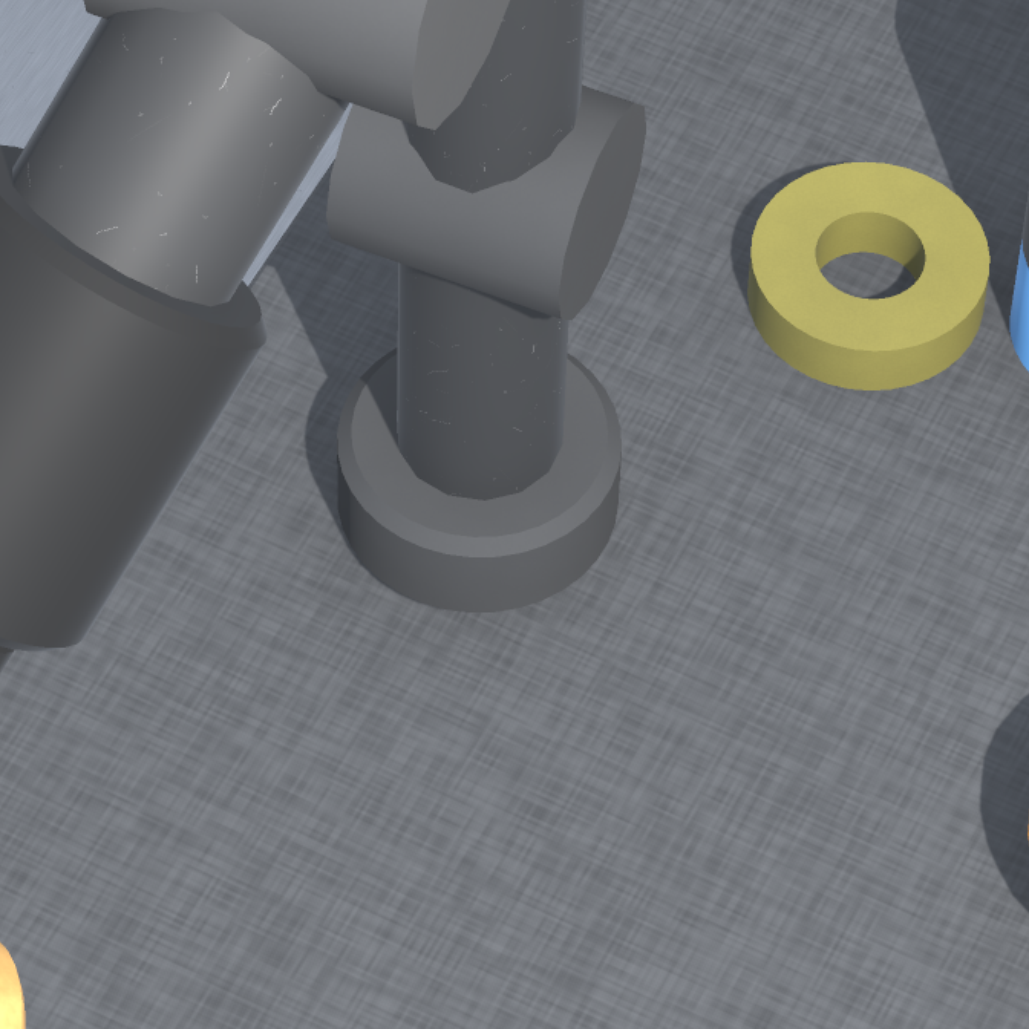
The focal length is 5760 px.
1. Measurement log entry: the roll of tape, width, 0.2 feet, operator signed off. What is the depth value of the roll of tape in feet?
about 4.8 feet
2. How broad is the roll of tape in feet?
0.2 feet
